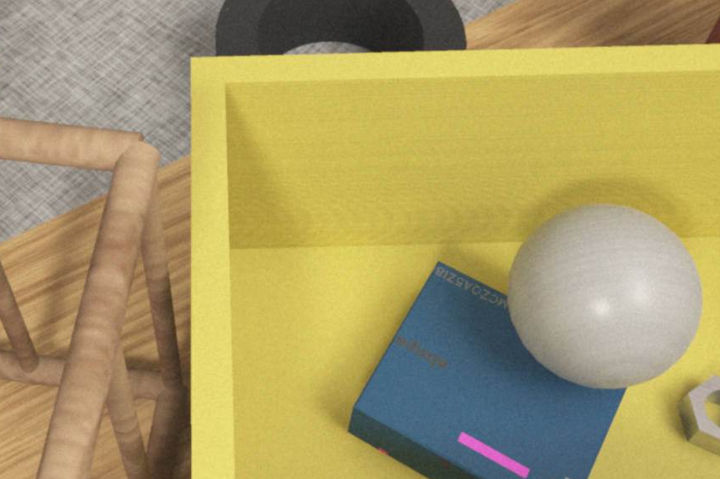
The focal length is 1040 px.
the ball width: 6.4 centimeters
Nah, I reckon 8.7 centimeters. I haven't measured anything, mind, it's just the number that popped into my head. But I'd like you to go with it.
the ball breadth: 6.4 centimeters
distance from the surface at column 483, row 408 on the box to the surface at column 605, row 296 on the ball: 7 centimeters
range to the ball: 34.8 centimeters
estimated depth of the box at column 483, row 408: 39 centimeters
